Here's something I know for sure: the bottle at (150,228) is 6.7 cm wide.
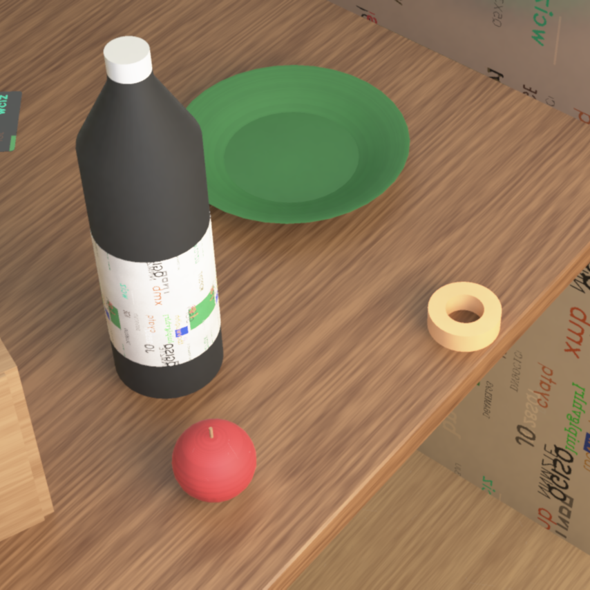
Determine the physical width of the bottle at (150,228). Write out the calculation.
Physical span = 6.7 cm (your figure)
So the width is 6.7 cm.
